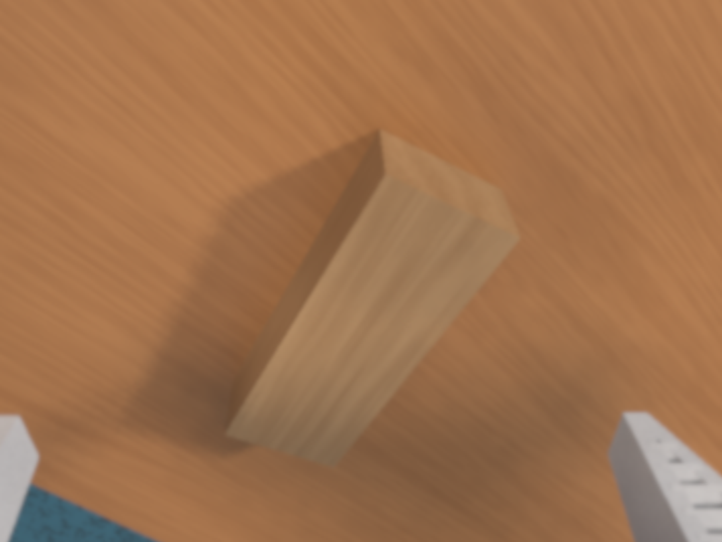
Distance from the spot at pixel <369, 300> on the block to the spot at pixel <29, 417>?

approx. 12.5 centimeters

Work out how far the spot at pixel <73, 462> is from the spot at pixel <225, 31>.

approx. 15.6 centimeters

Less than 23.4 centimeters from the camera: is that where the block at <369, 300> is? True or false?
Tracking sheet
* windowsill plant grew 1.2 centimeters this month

true

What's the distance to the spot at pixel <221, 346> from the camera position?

approx. 19.5 centimeters

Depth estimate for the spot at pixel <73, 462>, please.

approx. 22.4 centimeters

